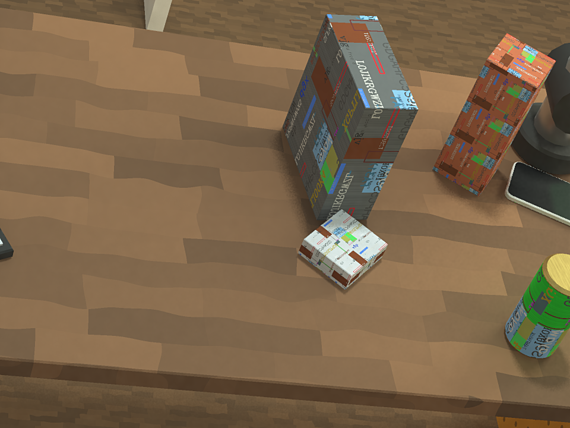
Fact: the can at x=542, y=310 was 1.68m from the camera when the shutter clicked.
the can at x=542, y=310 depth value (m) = 1.68
